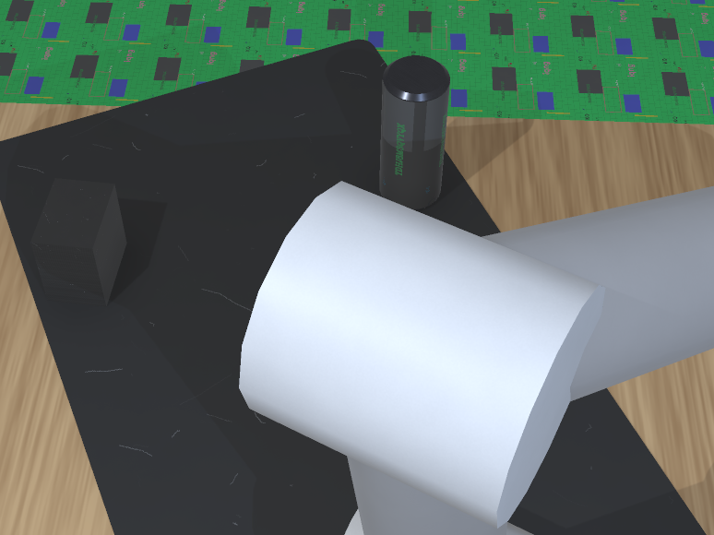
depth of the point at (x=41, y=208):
41.8 inches
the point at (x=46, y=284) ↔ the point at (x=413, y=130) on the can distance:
12.4 inches
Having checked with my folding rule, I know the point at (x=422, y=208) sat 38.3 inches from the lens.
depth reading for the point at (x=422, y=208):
38.3 inches
